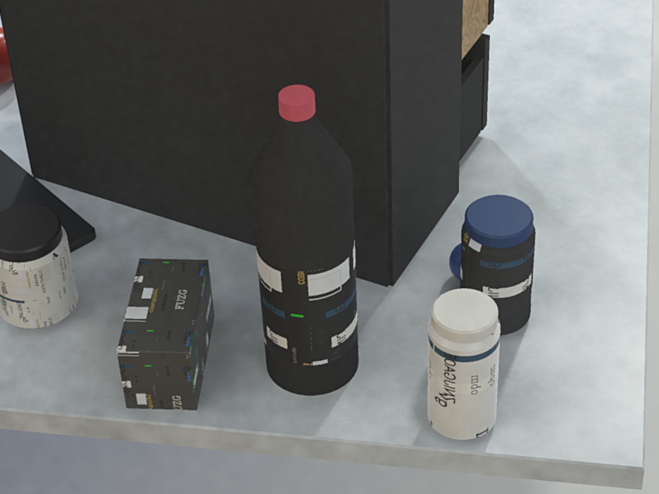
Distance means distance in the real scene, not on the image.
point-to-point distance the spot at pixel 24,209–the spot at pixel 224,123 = 21 cm
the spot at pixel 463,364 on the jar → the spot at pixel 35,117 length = 58 cm
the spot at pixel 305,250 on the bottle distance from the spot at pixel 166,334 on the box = 17 cm
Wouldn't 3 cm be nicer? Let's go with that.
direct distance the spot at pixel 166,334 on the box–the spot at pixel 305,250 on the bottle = 17 cm
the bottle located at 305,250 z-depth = 140 cm
